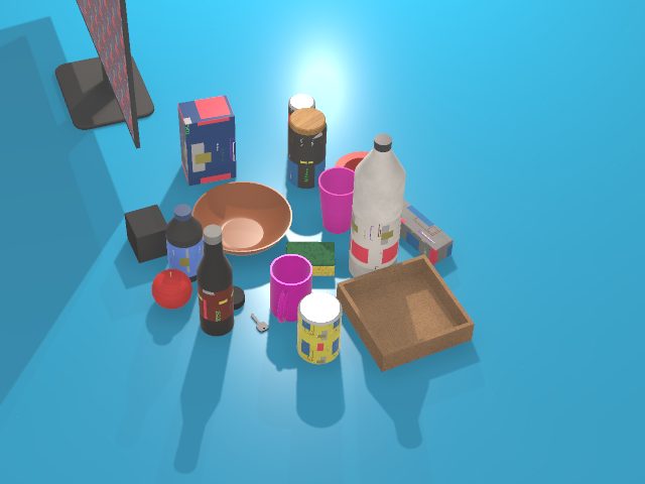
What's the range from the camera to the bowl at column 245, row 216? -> 2.35 m
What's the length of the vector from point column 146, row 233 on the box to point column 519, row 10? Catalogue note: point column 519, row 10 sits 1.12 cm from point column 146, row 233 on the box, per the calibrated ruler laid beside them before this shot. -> About 1.12 m, going by the photo. Is 1.12 cm a typo?
